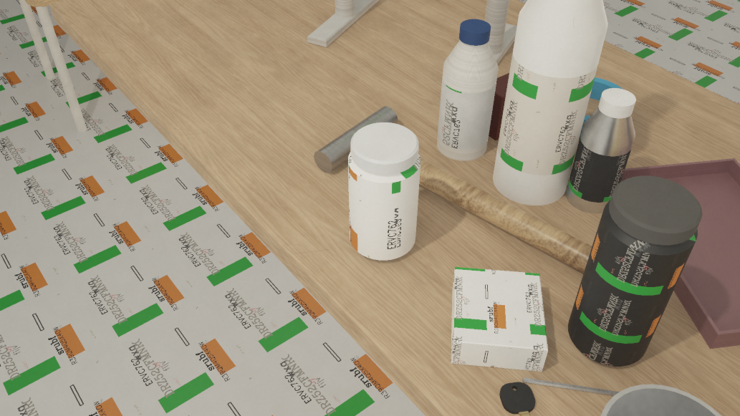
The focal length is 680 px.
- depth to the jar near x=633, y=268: 47.5 cm.
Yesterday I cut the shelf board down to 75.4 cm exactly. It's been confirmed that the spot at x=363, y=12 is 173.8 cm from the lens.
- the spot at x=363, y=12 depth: 173.8 cm.
